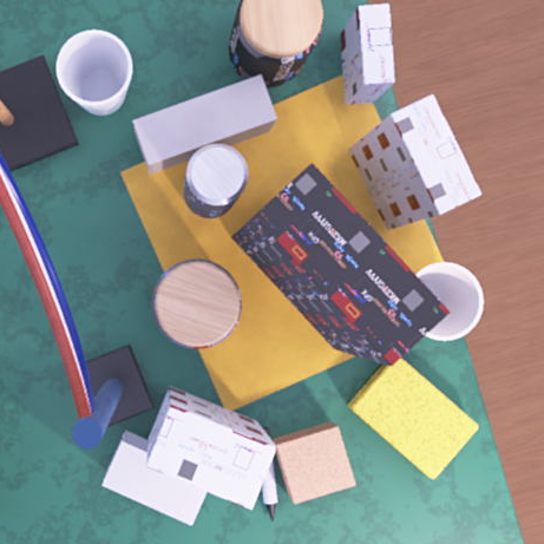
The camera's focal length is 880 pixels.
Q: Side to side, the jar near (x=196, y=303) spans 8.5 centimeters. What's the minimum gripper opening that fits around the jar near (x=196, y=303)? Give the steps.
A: True size ≈ 8.5 cm (given)
There's nothing to calculate: the width is 8.5 cm.
